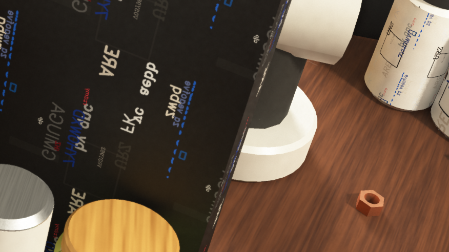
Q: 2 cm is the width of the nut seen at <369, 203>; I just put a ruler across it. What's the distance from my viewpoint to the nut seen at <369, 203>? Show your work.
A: Physical size ≈ 2.0 cm, as given
Edge pixels: (358, 198), (382, 208)
Apparent size = √((382 − 358)² + (208 − 198)²) = 26 px
Focal length ≈ 1230 px
Distance from the camera = focal length × physical size / apparent size = 1230 × 2.0 / 26 = 94.6 cm
